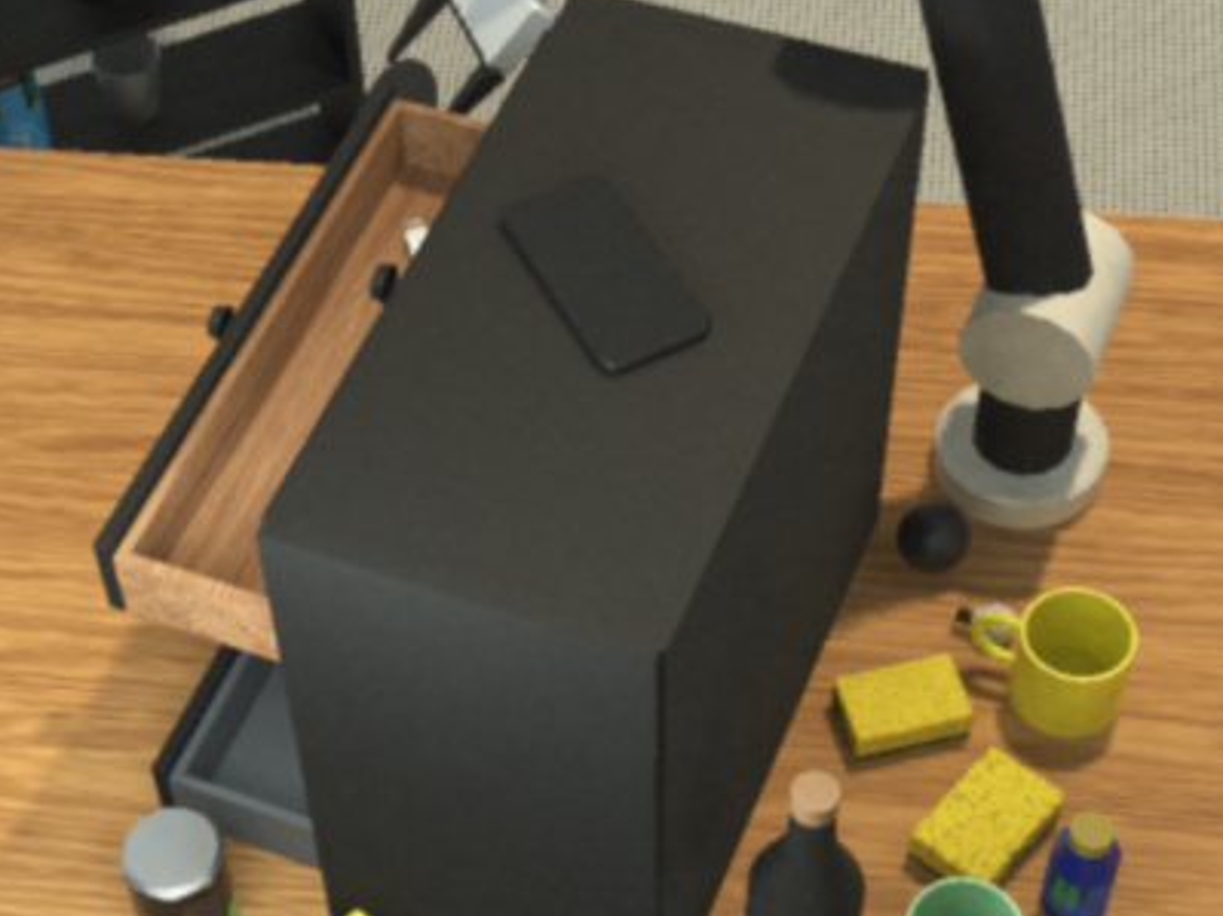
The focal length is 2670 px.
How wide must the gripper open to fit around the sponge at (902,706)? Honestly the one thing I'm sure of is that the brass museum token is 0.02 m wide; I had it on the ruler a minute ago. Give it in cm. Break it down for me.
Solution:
Distance from the camera ≈ 199.5 cm
Endpoints: (892, 665), (912, 748)
Span in the image = √((912 - 892)² + (748 - 665)²) = 85 px
Physical span = distance from the camera · span in the image / focal length = 199.5 · 85 / 2670 = 6.4 cm
